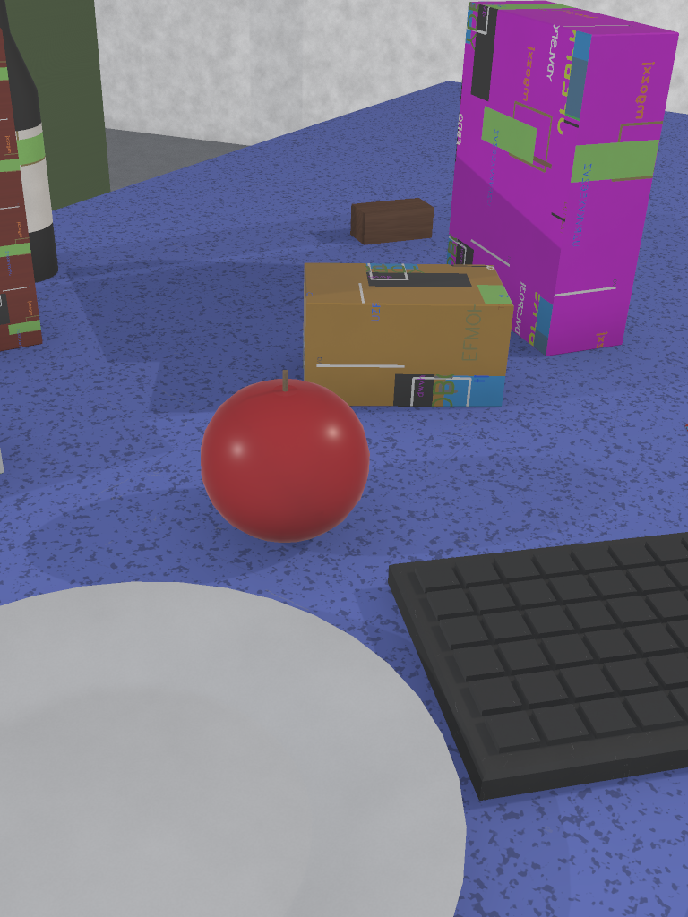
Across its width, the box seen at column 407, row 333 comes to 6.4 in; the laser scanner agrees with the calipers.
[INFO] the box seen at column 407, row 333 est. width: 6.4 in
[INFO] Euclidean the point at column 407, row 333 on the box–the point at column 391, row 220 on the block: 16.4 in
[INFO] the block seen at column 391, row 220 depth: 46.4 in
